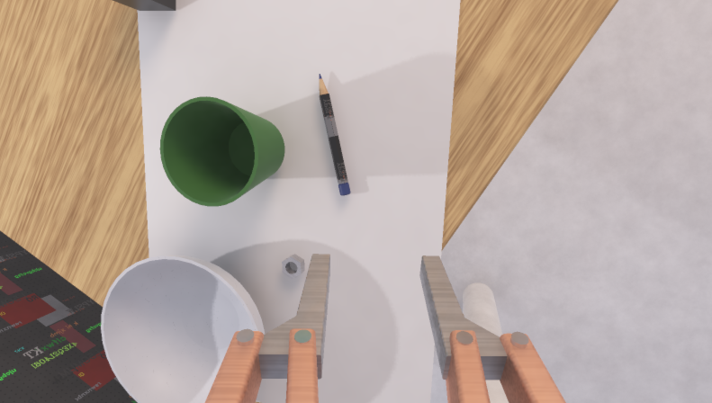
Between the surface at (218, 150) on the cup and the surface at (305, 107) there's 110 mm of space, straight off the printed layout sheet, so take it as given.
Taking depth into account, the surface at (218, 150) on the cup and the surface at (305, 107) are 110 mm apart.
